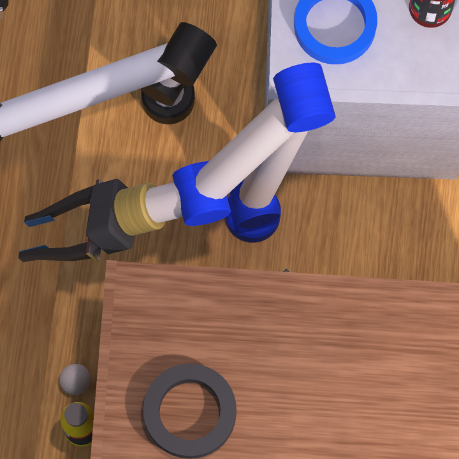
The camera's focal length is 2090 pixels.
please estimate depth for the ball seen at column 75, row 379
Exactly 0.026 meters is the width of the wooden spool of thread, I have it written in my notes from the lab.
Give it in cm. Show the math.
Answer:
Actual span: about 4.2 cm
Edges: (60, 379), (90, 379)
Span in pixels = 90 - 60 = 30 px
Depth = focal length * actual span / span in pixels = 2090 * 4.2 / 30 = 292.6 cm
